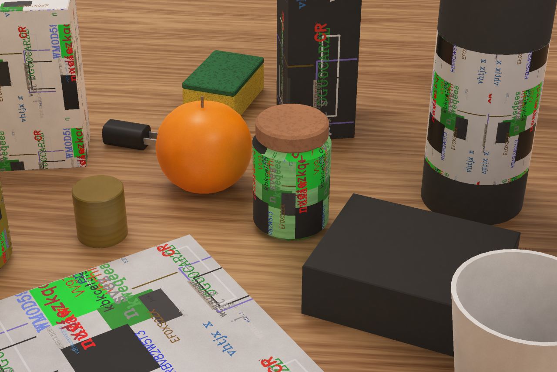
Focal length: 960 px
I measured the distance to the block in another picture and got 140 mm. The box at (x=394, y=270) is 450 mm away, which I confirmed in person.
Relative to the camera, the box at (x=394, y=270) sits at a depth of 450 mm.
